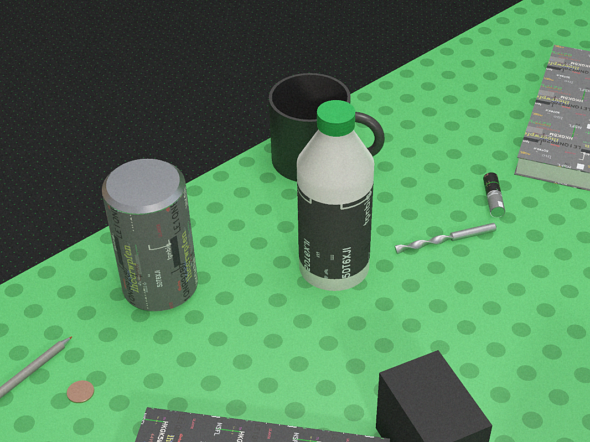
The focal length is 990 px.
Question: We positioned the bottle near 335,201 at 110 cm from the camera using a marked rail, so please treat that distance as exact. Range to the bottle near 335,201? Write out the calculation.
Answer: Distance from the camera = 110.0 cm (your figure)
No estimate is needed, so the answer is 110.0 cm.
